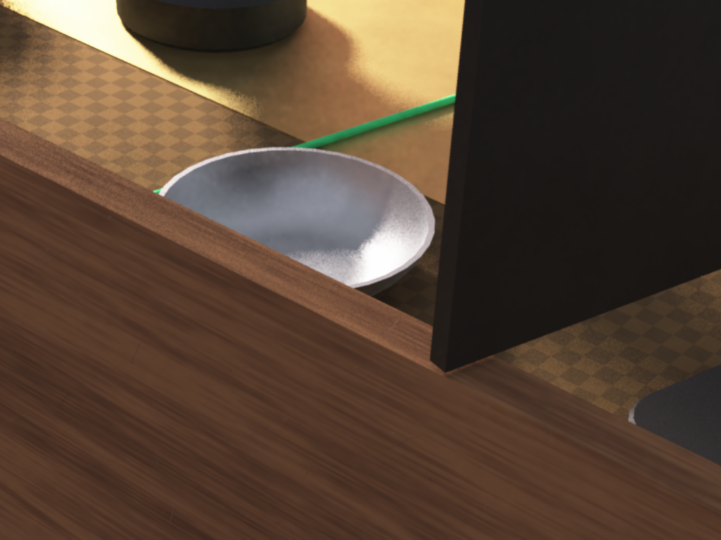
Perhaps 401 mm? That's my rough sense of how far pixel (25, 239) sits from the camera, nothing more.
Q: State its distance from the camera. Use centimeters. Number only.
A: 66.8
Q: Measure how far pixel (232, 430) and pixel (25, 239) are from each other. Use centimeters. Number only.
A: 11.2
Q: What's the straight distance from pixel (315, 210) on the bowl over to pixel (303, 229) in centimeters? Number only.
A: 1.3
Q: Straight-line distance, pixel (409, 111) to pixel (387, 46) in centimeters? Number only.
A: 9.5
